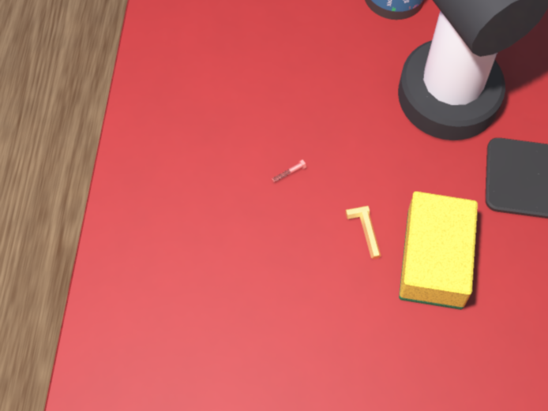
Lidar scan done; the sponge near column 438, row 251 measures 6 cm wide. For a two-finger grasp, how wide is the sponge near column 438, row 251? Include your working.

True span = 6.0 cm (given)
Answer: 6.0 cm
